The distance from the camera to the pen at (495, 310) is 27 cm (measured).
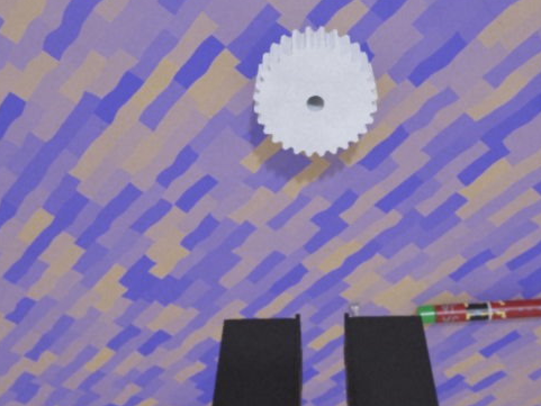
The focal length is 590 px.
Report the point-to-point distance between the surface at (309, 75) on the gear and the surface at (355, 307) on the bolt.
12.7 cm.

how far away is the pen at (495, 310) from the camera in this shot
27 cm.

